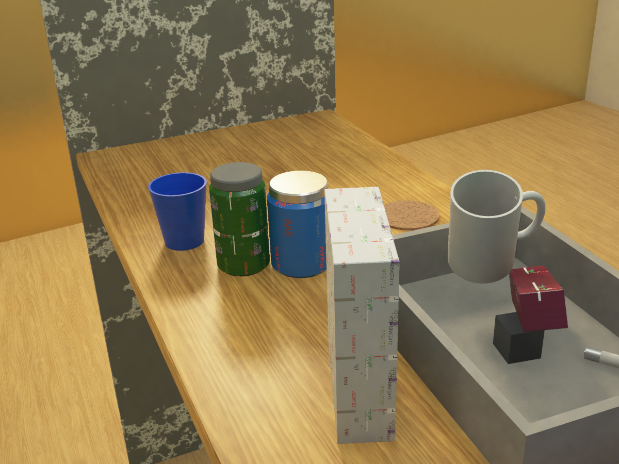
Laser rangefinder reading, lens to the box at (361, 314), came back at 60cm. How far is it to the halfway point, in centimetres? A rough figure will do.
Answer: 30
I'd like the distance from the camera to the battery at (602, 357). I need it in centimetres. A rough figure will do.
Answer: 74
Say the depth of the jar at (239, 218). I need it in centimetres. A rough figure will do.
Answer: 88
